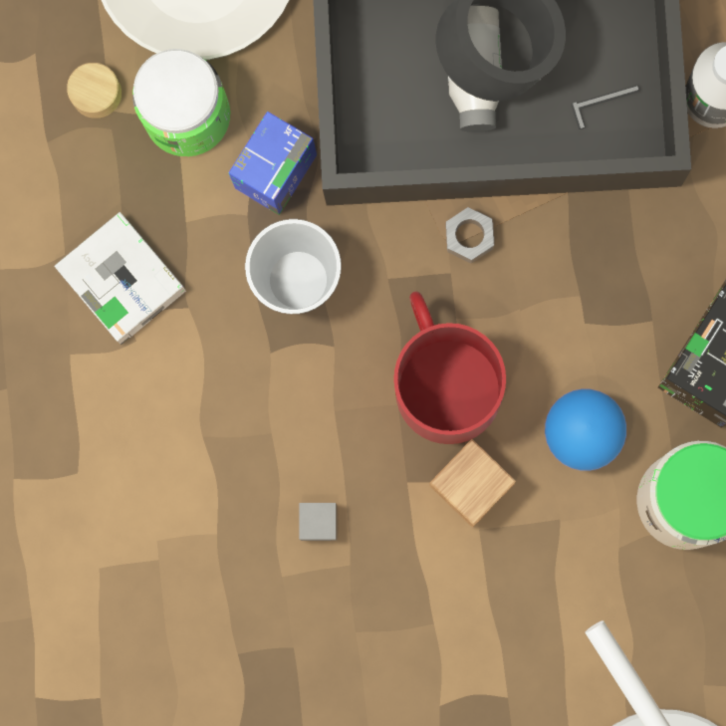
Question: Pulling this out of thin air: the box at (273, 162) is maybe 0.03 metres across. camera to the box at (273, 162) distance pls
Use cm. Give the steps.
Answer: Real size ≈ 5.4 cm
Edge pixels: (246, 146), (300, 180)
Size in the image = sqrt((300 - 246)^2 + (180 - 146)^2) = 64 px
Focal length ≈ 2310 px
Distance = focal length * real size / size in the image = 2310 * 5.4 / 64 = 194.9 cm
